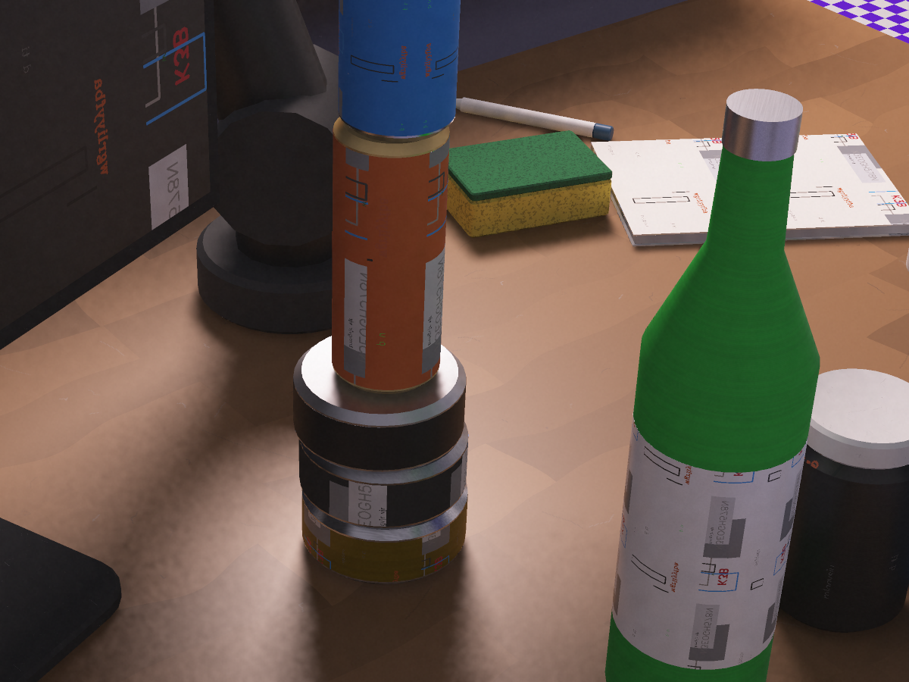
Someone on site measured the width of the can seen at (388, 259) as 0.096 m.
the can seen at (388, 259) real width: 0.096 m.
